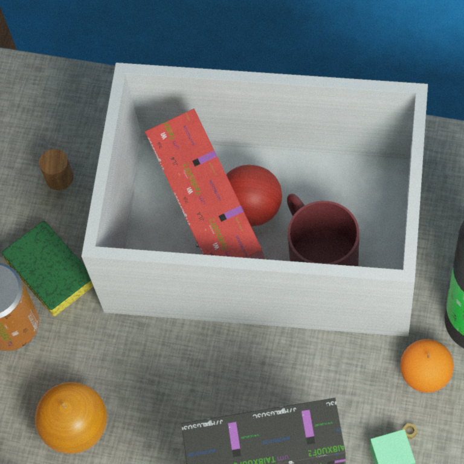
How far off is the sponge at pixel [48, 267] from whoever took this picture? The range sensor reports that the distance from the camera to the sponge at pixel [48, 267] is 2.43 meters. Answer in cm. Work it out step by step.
Depth = 243.0 cm (from the question)
There's nothing to calculate: the depth is 243.0 cm.
